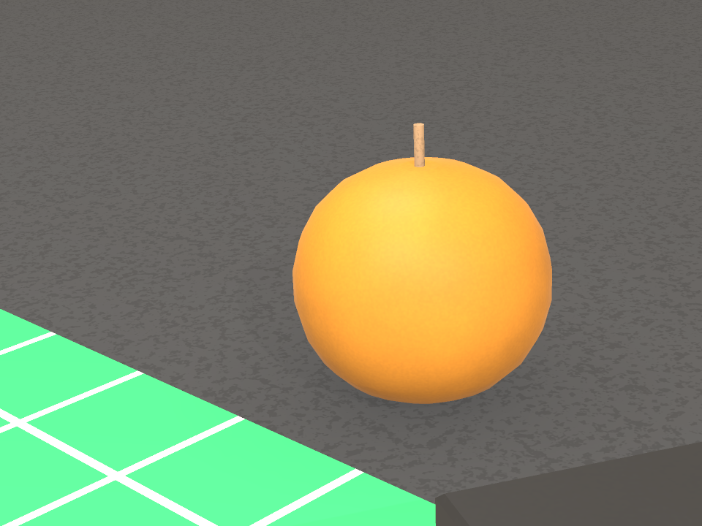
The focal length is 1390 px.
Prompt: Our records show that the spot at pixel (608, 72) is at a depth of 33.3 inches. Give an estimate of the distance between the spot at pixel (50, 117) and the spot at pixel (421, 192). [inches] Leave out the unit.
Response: 17.3

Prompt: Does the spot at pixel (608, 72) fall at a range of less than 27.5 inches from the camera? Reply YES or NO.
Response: NO

